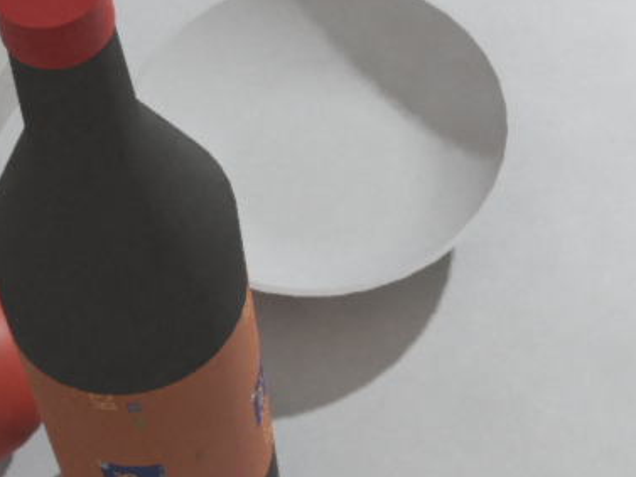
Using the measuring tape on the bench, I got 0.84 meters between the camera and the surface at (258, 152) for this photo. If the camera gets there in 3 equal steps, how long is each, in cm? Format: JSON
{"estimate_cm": 28}
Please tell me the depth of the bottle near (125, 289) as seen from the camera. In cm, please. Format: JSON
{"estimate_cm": 58.4}
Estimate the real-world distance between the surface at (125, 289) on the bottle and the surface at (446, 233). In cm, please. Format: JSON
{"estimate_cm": 23.4}
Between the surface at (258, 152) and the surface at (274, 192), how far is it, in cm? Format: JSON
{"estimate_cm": 2}
